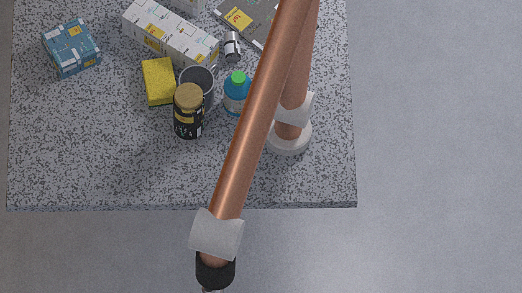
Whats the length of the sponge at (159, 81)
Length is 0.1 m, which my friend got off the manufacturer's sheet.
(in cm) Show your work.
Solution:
Physical size = 10.0 cm (from the question)
No estimate is needed, so the answer is 10.0 cm.
